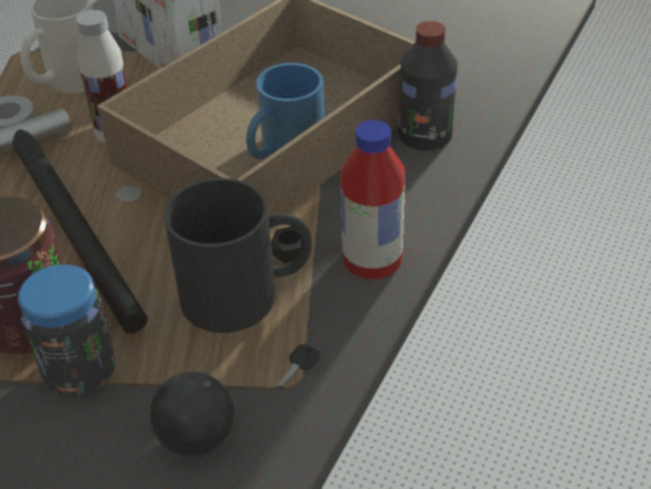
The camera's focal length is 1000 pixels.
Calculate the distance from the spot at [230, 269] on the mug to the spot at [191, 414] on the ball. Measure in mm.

Roughly 137 millimetres

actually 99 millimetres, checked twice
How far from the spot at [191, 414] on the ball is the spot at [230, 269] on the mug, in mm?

99 millimetres

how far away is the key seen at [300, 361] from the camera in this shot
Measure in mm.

Roughly 621 millimetres

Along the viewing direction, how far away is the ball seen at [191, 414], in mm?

Roughly 546 millimetres

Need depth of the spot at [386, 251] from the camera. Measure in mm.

Roughly 662 millimetres

